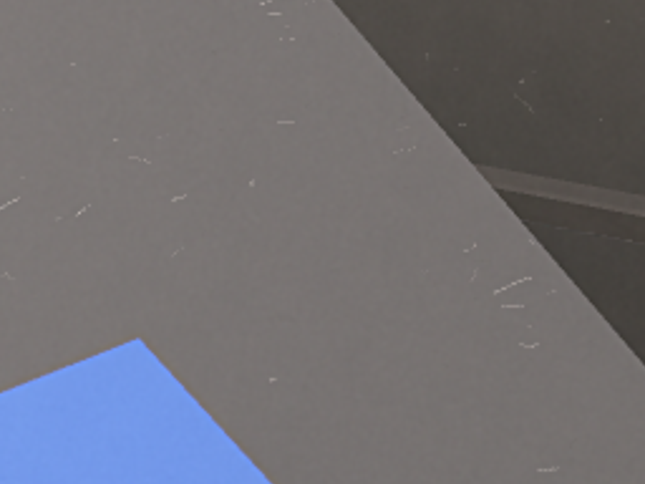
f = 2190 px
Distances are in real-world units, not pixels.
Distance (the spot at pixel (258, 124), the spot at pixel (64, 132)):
2.5 cm
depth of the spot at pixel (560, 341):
25 cm
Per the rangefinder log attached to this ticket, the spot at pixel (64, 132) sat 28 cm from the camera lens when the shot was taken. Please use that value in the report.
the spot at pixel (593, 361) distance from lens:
24.6 cm
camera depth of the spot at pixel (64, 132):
28 cm
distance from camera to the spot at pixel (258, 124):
28.2 cm
